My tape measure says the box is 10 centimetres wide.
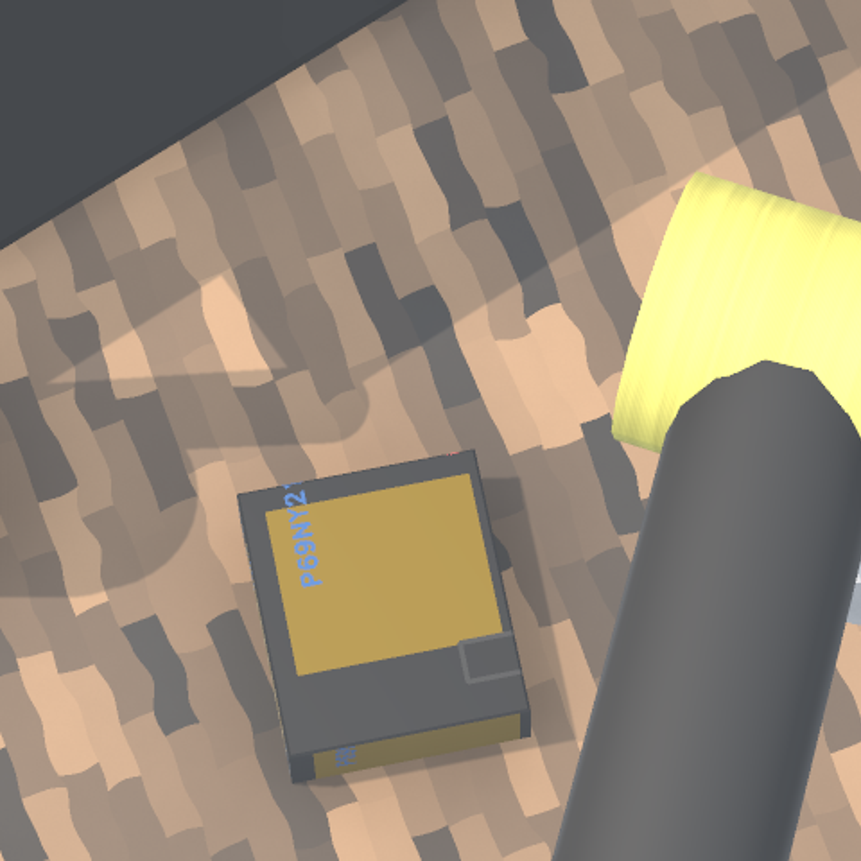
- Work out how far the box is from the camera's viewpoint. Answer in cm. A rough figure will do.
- The camera is 227 centimetres from the box.
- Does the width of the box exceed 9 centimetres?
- Yes
